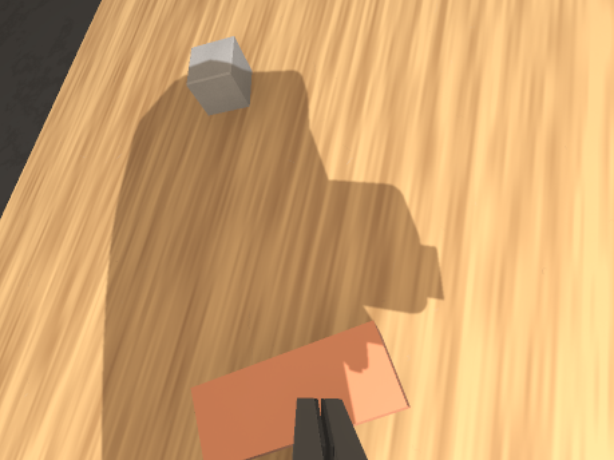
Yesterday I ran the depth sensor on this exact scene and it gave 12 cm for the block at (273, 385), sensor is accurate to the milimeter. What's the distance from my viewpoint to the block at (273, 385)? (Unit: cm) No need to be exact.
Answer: It's 12 cm, as stated.
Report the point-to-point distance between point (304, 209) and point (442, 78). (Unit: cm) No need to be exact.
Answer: I get 8 cm.
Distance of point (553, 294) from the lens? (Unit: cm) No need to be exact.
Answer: The depth is 13 cm.
